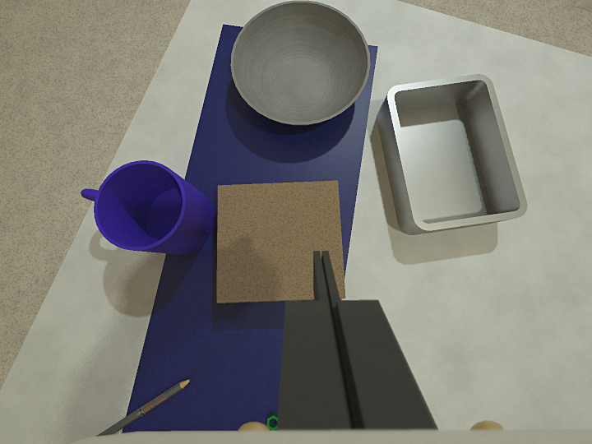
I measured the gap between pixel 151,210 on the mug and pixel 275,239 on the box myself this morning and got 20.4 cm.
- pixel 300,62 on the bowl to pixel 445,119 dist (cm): 25
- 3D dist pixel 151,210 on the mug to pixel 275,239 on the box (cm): 20.4
